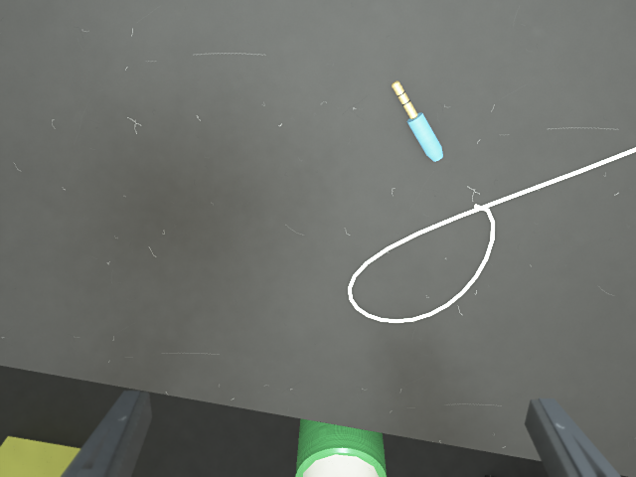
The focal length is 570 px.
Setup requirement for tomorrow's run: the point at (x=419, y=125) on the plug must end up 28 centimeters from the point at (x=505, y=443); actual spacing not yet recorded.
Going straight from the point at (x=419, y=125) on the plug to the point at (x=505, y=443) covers 33.3 centimeters.
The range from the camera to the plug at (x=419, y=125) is 41.9 centimeters.
